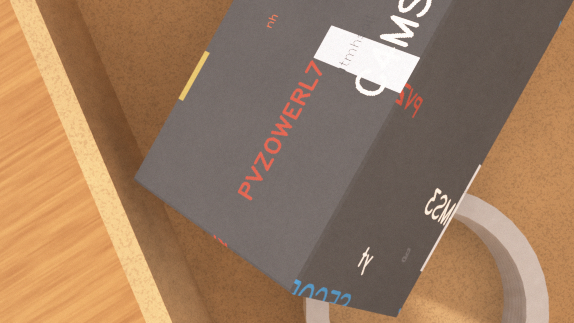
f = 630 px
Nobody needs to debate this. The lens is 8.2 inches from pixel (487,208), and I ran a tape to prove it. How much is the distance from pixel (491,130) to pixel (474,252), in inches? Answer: 2.5
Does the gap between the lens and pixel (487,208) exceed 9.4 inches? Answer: No.
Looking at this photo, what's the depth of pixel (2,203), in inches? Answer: 9
